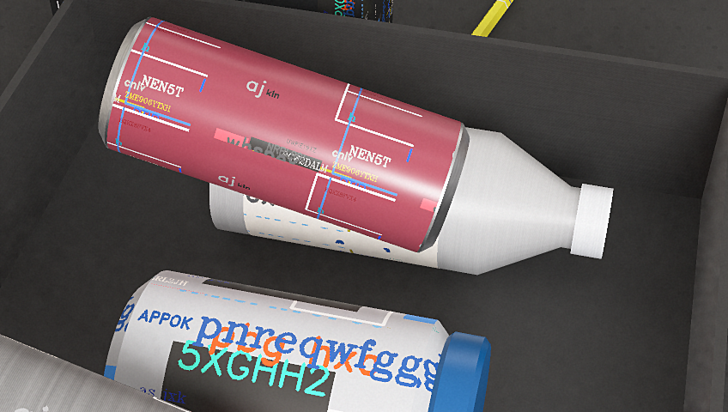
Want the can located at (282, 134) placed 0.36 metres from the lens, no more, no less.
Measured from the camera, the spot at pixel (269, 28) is 0.593 metres away.
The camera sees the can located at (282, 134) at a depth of 0.478 metres.
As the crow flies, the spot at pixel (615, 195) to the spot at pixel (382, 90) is 0.118 metres.
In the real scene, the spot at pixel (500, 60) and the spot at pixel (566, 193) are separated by 0.071 metres, point to point.
